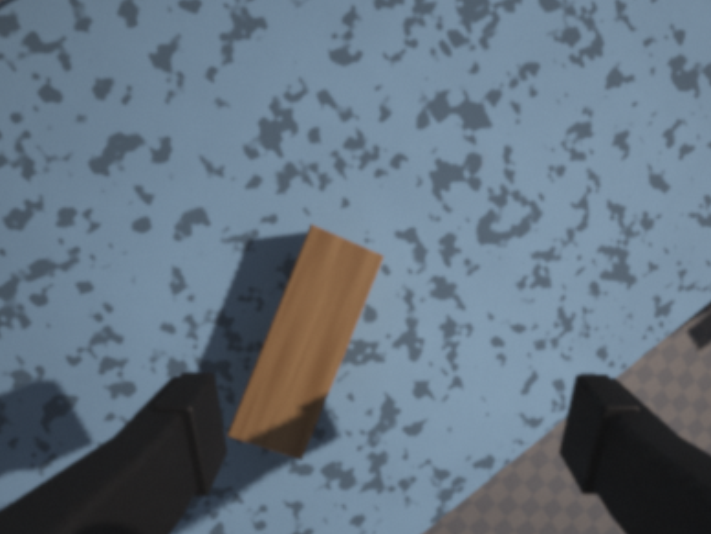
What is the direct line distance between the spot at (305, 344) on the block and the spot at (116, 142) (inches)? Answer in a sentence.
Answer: The Euclidean distance from the spot at (305, 344) on the block to the spot at (116, 142) measures 3.8 in.
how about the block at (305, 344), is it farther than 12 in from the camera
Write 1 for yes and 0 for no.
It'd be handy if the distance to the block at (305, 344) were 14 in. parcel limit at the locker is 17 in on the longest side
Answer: 0
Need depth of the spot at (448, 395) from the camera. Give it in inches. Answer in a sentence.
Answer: The depth of the spot at (448, 395) is 7 in.
